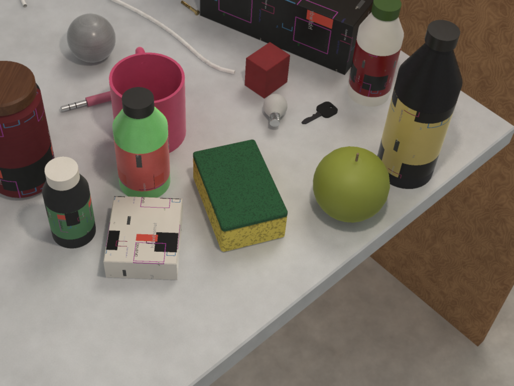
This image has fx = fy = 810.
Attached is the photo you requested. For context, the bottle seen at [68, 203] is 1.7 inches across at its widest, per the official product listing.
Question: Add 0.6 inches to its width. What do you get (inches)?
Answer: That would be 2.3 inches.

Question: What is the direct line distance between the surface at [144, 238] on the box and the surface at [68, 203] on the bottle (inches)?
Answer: 3.2 inches

